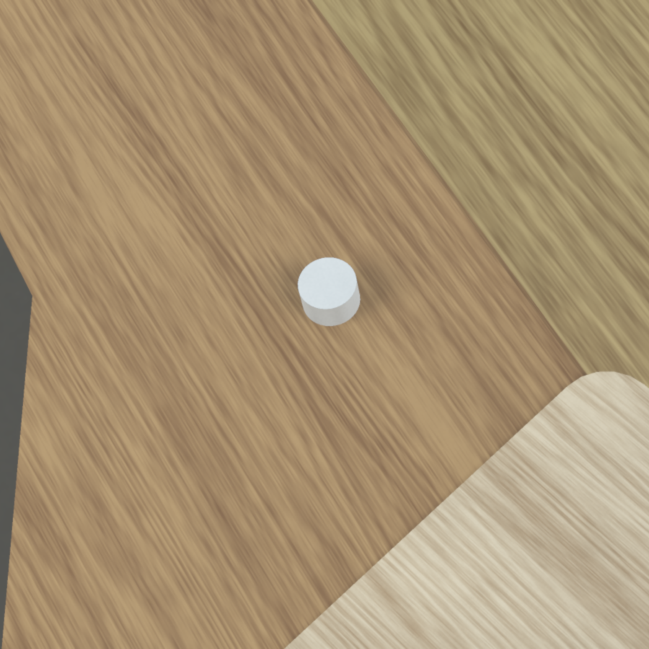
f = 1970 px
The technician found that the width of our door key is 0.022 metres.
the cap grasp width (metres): 0.019
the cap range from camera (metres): 0.634
